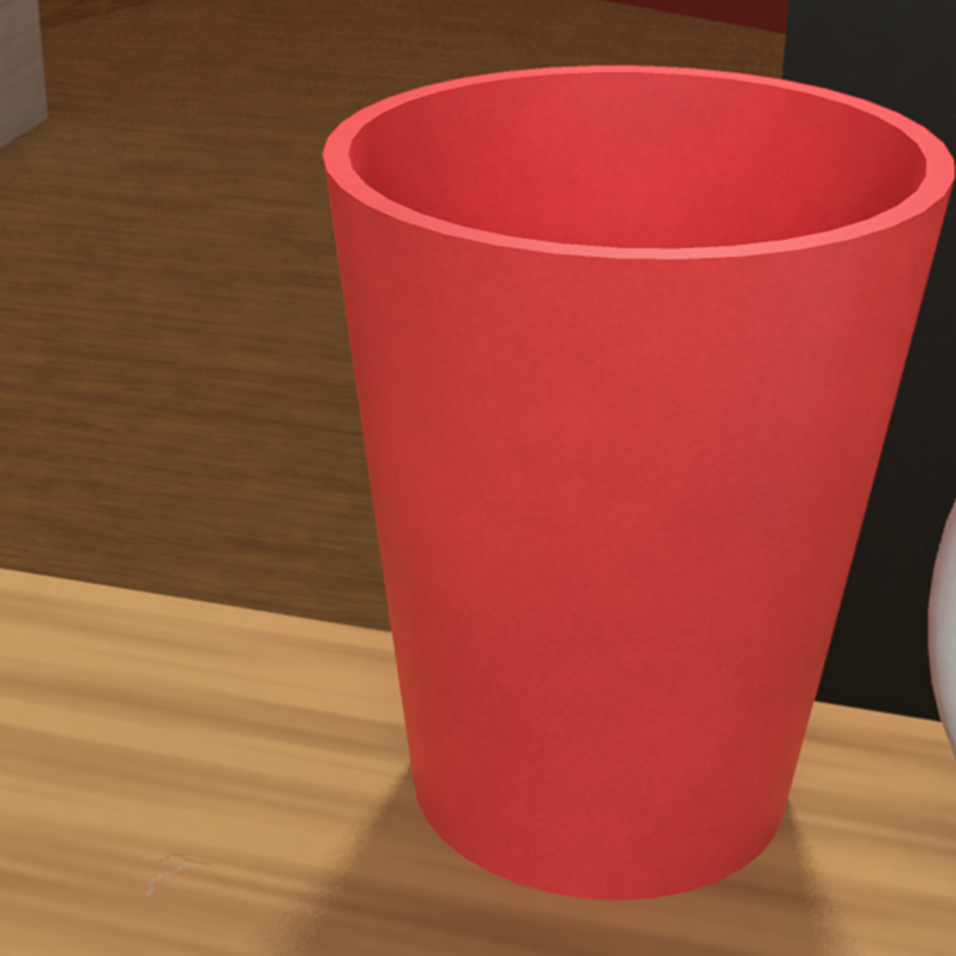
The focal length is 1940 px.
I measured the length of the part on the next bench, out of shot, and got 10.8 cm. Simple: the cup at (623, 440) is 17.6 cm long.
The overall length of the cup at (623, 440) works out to 17.6 cm.
